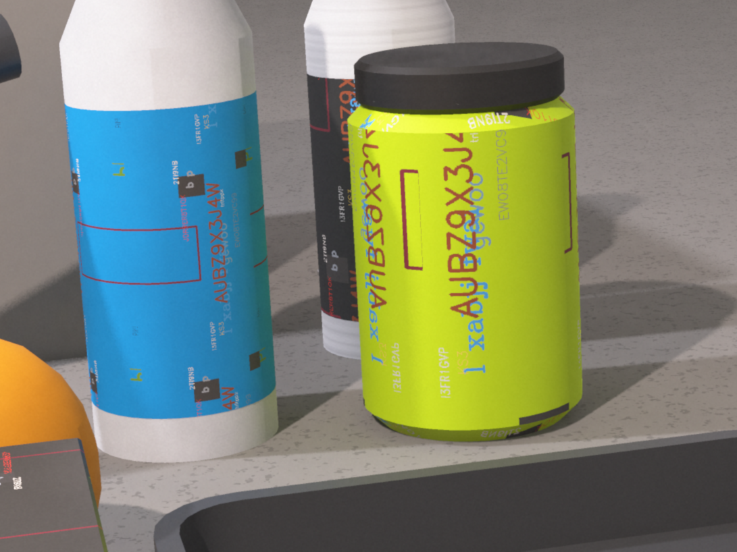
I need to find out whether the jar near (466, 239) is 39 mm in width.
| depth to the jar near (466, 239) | 592 mm. |
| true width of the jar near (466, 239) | 73 mm. |
